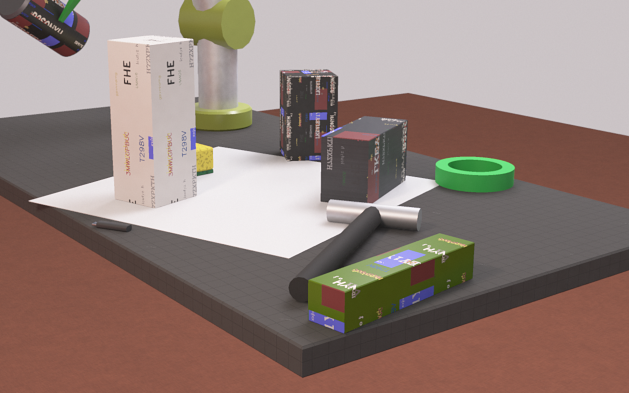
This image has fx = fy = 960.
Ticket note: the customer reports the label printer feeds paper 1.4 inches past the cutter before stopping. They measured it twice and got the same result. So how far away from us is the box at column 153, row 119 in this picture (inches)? around 46.2 inches
